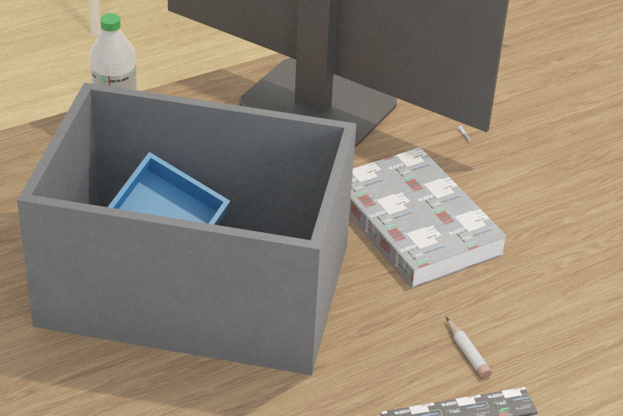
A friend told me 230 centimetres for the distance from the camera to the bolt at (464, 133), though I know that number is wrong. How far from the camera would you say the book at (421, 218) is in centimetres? 199 centimetres
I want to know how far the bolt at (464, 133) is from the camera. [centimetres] 219 centimetres
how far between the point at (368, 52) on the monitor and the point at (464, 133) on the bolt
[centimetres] 21 centimetres
